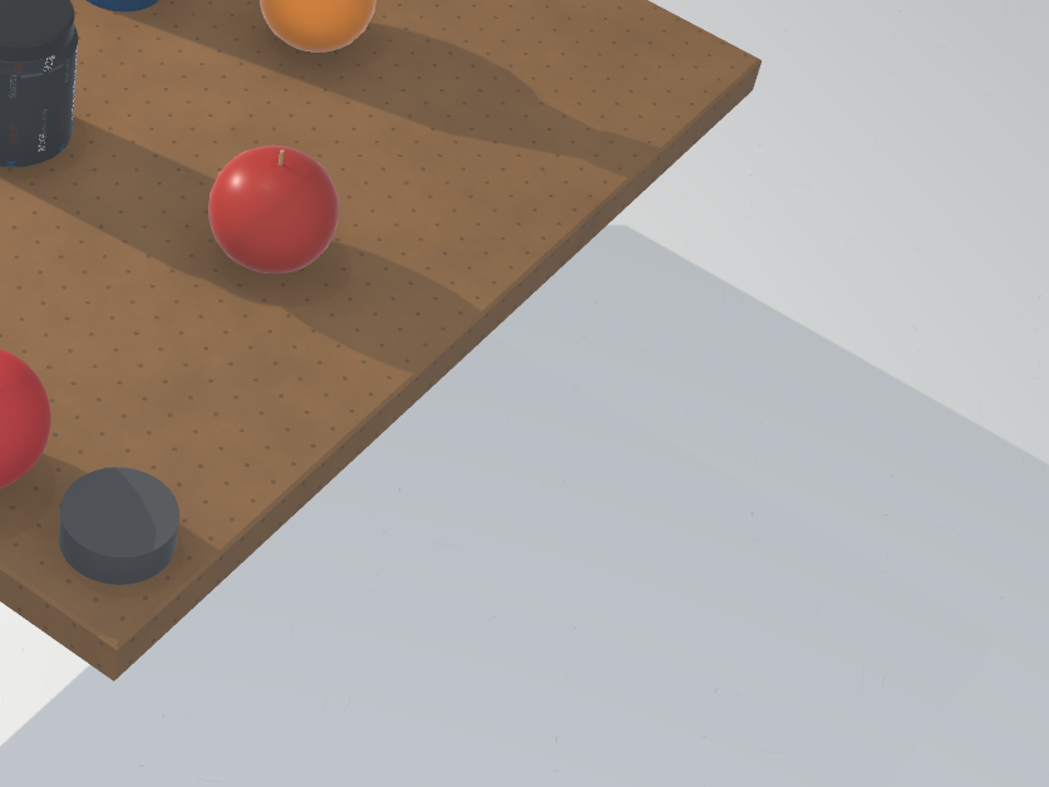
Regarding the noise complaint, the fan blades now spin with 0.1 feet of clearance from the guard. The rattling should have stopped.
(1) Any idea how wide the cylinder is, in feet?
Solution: About 0.2 feet.
